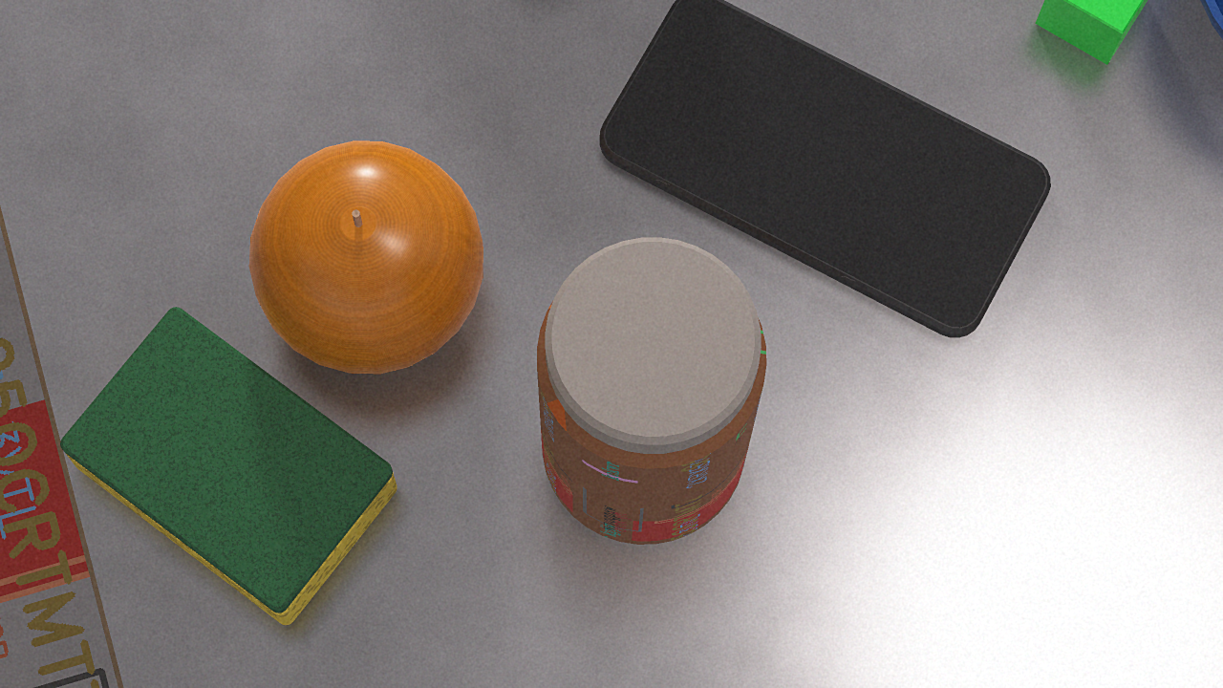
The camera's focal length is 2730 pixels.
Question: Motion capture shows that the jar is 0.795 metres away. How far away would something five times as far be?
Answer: It works out to 3.975 metres.

